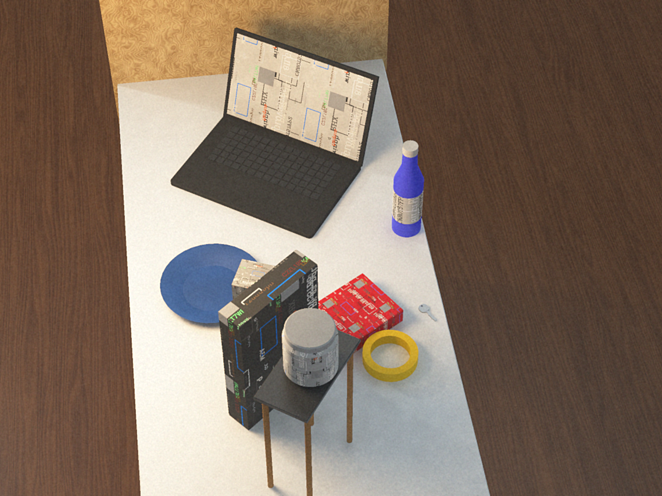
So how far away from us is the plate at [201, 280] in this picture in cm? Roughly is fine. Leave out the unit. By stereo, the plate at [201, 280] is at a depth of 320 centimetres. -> 320
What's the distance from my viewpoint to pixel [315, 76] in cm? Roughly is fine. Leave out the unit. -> 338
